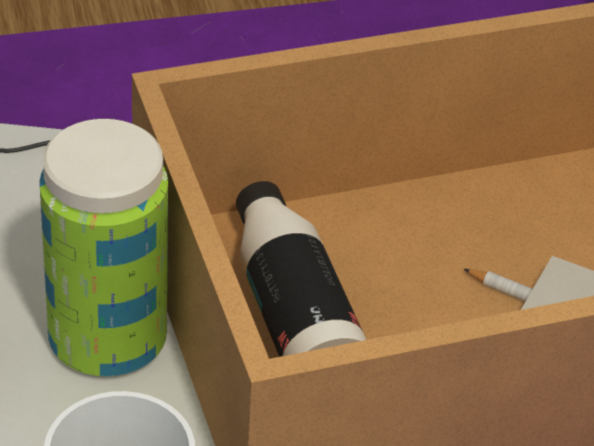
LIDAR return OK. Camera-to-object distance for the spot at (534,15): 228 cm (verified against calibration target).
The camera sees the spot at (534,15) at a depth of 228 cm.
